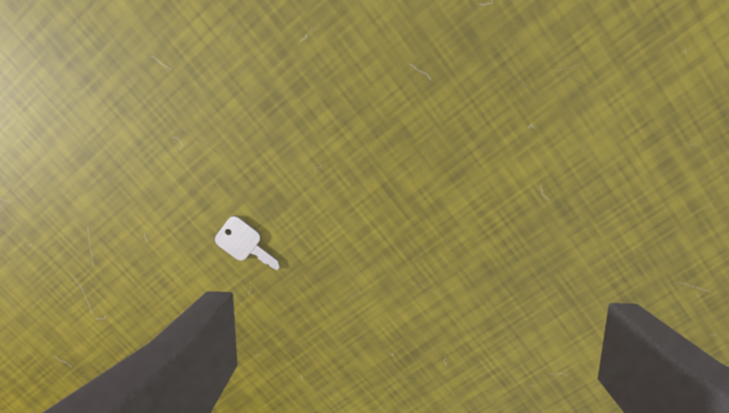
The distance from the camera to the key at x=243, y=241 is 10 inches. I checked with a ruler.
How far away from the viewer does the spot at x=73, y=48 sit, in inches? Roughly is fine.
9
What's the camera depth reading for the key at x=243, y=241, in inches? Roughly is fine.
10
